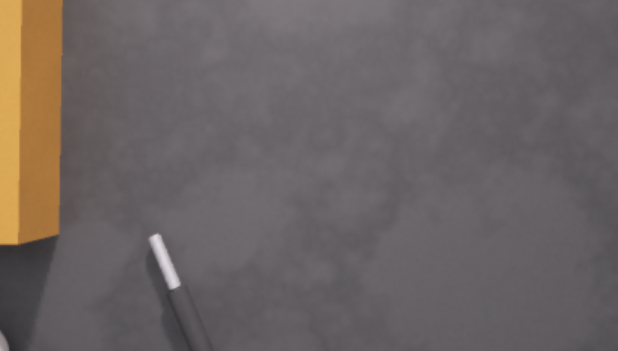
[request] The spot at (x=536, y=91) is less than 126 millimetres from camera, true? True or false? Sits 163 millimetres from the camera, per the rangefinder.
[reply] False.
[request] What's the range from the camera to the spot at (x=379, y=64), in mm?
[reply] Roughly 158 millimetres.
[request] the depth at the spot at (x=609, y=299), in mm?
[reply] Roughly 164 millimetres.
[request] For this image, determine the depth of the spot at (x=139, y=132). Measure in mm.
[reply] Roughly 150 millimetres.
